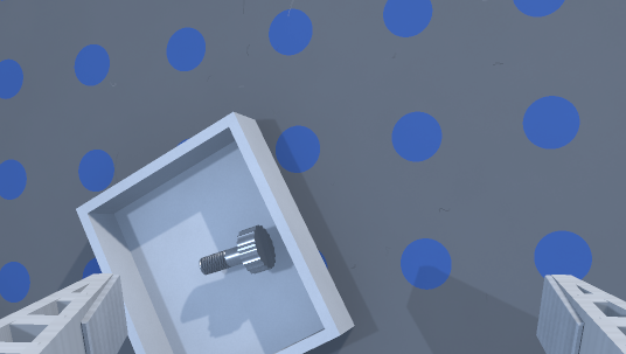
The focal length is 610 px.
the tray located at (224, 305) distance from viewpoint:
268 mm
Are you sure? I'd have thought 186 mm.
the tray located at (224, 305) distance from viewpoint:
268 mm
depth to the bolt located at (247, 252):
246 mm
